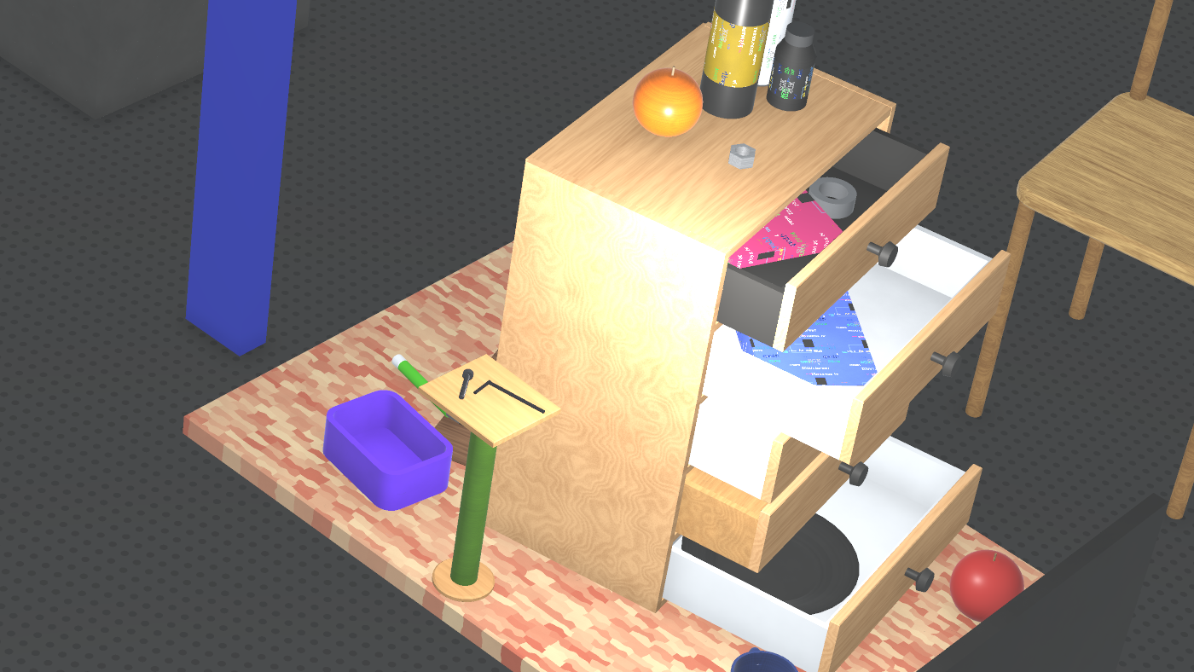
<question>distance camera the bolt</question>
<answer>About 334 cm</answer>
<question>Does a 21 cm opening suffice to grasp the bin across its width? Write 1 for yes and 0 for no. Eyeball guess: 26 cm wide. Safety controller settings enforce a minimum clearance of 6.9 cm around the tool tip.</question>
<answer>1</answer>
